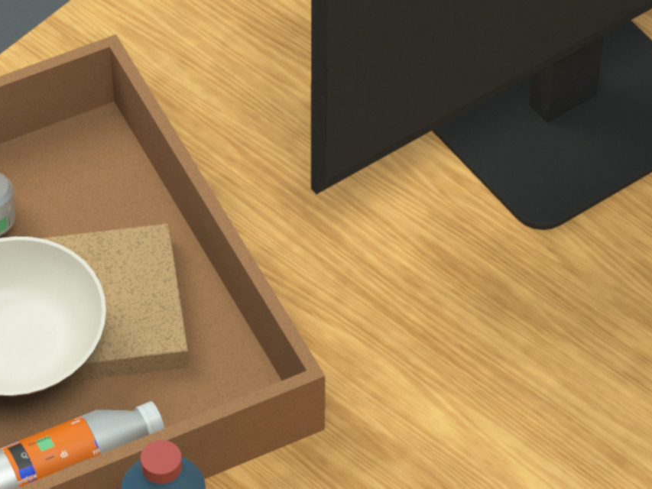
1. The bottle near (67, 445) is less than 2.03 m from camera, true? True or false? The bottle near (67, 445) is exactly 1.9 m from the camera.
true
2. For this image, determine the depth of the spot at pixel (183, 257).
That's 2.05 m.
